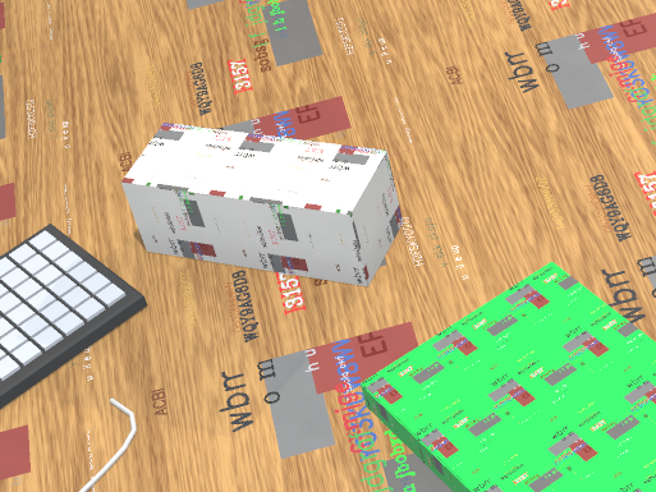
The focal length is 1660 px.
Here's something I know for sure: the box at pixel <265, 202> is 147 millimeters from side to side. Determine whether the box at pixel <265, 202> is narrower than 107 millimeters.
No.

